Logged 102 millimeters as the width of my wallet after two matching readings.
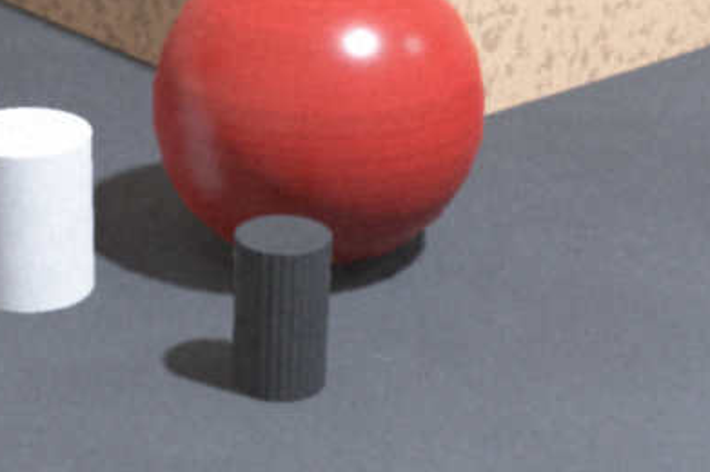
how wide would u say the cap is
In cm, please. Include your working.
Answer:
Distance ≈ 35.0 cm
Endpoints: (233, 307), (327, 309)
Size in pixels = √((327 - 233)² + (309 - 307)²) = 94 px
Focal length ≈ 1920 px
Physical size = distance · size in pixels / focal length = 35.0 · 94 / 1920 = 1.7 cm
